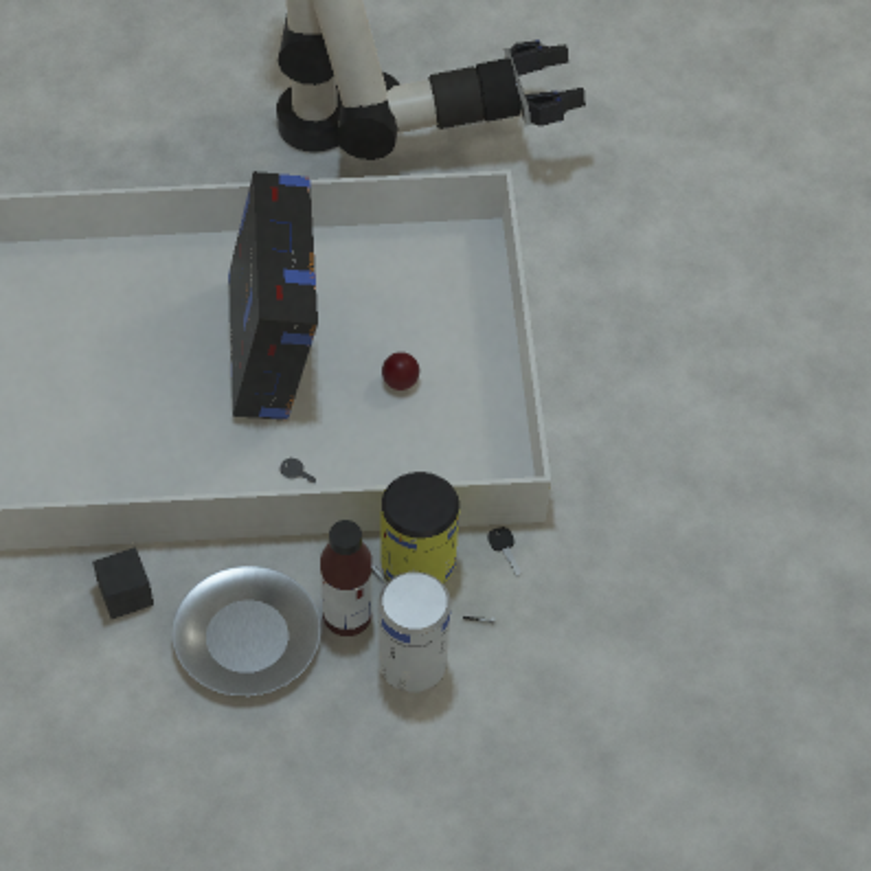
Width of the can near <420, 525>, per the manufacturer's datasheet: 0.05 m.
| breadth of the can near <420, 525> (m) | 0.05 |
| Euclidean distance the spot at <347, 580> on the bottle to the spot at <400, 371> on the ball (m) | 0.21 |
